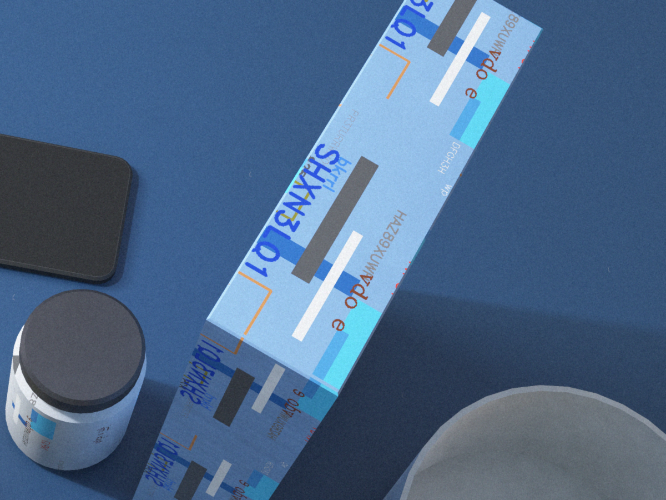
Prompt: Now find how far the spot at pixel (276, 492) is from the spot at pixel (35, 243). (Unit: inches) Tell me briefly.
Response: The distance is about 7.3 inches.

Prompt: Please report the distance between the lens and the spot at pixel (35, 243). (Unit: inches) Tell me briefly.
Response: Roughly 35.5 inches from the viewpoint.

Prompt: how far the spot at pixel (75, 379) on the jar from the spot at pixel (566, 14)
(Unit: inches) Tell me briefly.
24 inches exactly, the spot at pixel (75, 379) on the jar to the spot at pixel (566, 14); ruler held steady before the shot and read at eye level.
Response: I get 24 inches.

